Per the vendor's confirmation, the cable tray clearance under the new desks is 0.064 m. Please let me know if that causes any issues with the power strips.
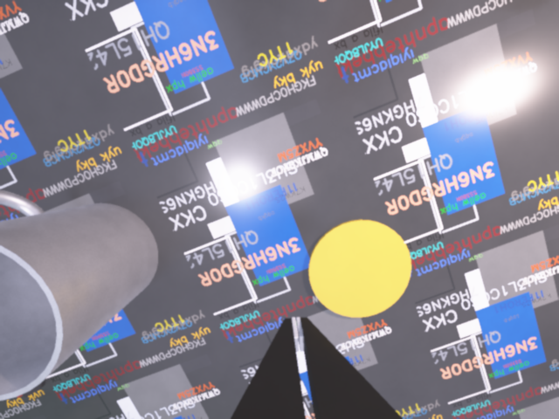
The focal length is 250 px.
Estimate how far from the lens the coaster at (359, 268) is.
approx. 0.221 m
